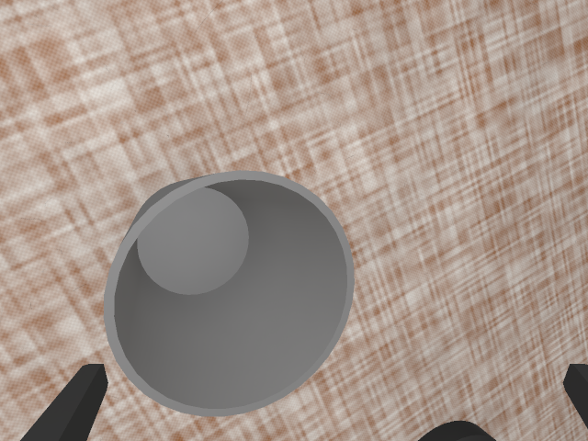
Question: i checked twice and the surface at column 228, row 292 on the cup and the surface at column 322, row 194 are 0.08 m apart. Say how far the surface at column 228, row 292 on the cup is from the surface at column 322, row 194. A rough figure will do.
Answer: 0.08 m

